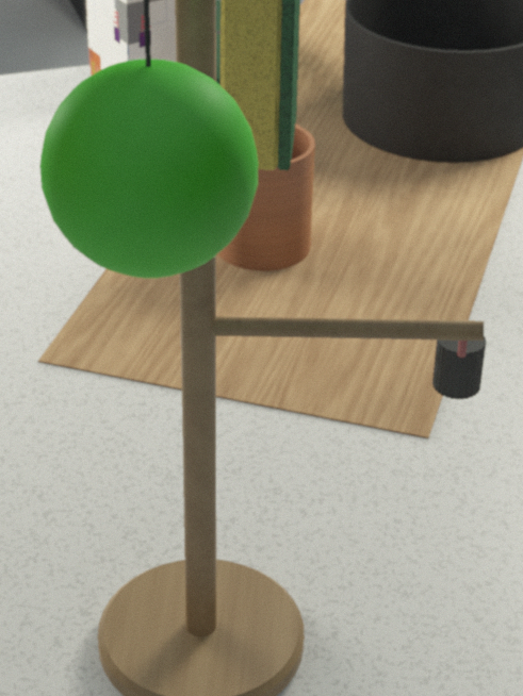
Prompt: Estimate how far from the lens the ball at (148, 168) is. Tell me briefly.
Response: 42.1 centimetres, roughly.

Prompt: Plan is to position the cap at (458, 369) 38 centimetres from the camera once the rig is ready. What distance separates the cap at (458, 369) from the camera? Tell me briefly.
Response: 63.8 centimetres, roughly.

